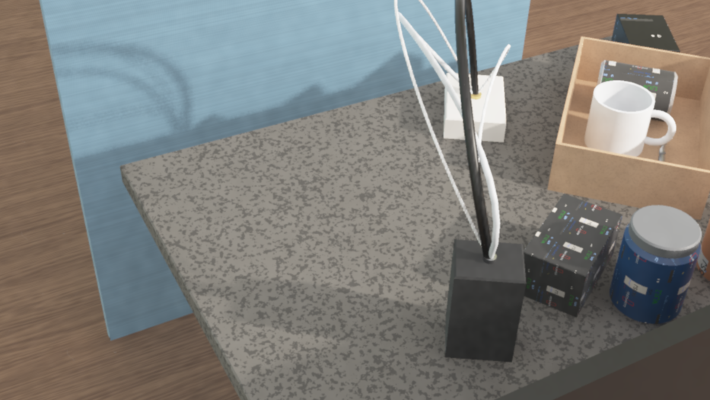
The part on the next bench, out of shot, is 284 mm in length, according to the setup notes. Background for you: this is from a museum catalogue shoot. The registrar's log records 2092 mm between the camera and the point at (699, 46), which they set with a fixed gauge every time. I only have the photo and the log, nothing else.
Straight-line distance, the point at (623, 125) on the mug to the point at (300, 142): 324 mm.
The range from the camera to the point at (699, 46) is 2092 mm.
